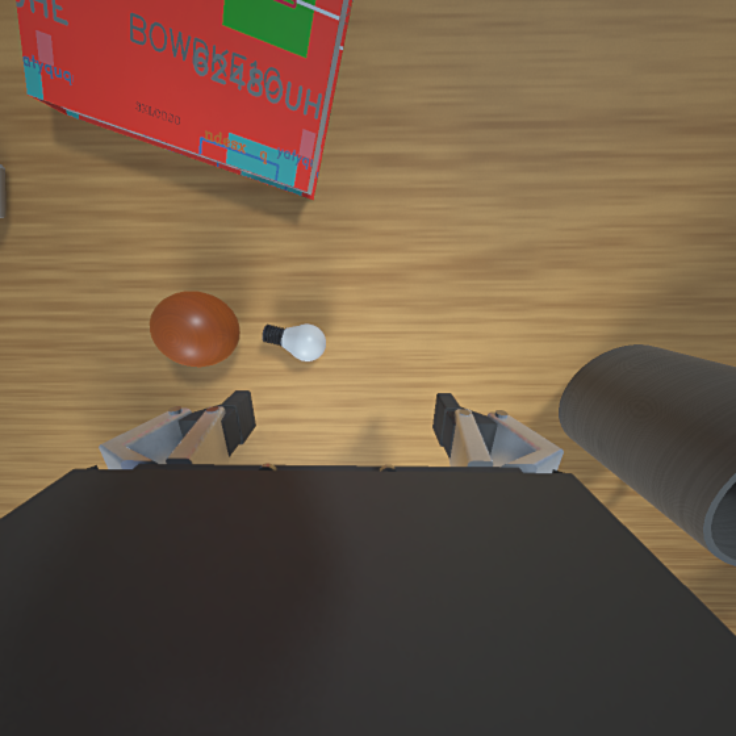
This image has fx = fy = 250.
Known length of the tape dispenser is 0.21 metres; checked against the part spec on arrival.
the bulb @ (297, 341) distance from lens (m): 0.15
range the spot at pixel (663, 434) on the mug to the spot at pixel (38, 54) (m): 0.33
